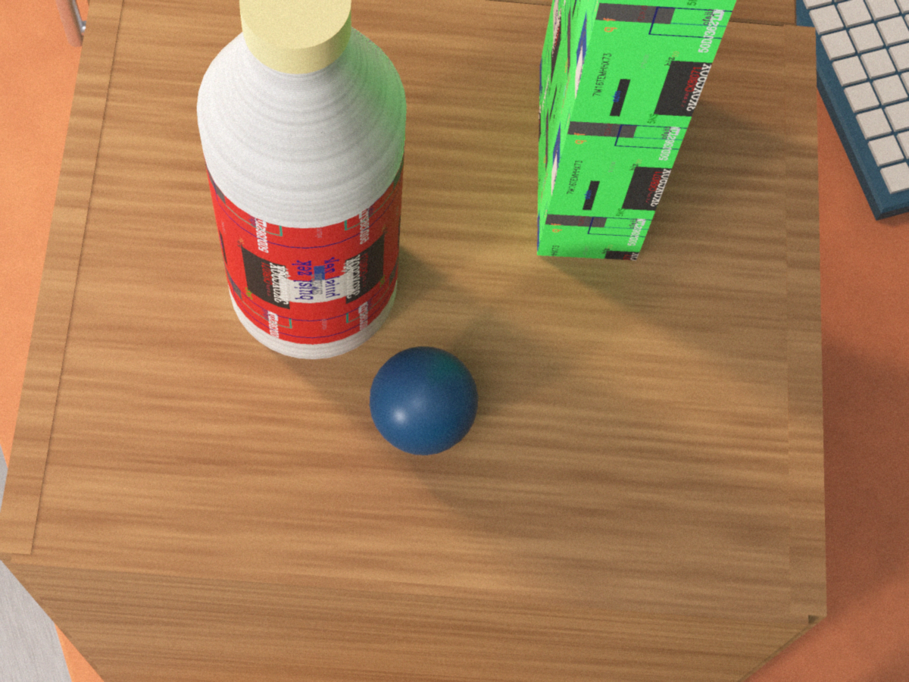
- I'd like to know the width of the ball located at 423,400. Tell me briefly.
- 3.8 cm or so.
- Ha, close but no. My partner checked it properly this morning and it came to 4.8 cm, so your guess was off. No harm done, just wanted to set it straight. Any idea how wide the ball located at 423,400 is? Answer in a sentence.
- The answer is 4.8 cm.
